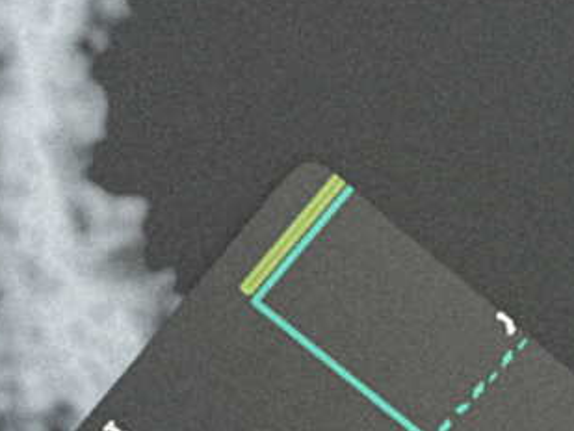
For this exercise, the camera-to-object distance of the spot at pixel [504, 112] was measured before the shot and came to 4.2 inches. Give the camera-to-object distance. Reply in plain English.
In camera coordinates, the spot at pixel [504, 112] has a depth of 4.2 inches.
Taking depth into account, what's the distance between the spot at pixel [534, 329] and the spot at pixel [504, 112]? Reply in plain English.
Straight-line distance, the spot at pixel [534, 329] to the spot at pixel [504, 112]: 1.2 inches.
